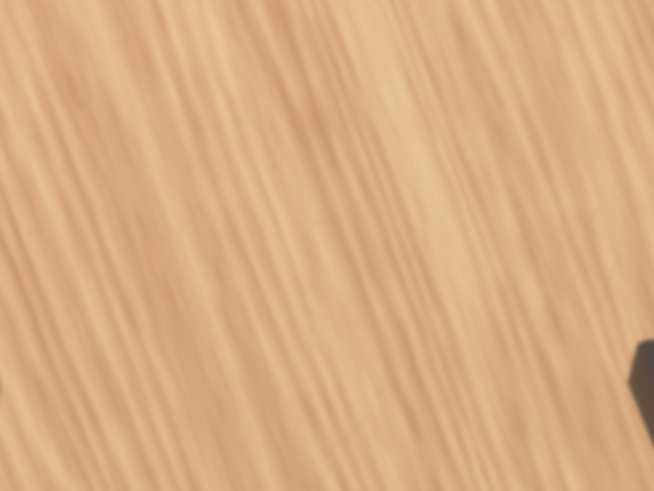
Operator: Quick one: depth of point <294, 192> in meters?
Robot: The depth is 0.39 meters.
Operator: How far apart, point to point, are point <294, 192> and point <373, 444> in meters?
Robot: That's roughly 0.09 meters.
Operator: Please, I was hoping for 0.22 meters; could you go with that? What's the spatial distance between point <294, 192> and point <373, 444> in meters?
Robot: Approximately 0.09 meters.
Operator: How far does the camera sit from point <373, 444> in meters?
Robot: It's roughly 0.39 meters from the lens.
